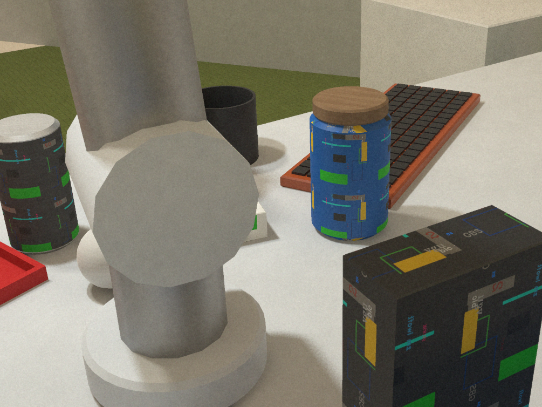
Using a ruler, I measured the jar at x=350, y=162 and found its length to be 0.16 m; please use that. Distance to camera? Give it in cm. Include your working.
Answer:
True span ≈ 16.0 cm (given)
Edges: (350, 86), (350, 240)
Span in pixels = 240 - 86 = 154 px
Focal length ≈ 700 px
Depth = focal length * true span / span in pixels = 700 * 16.0 / 154 = 72.7 cm
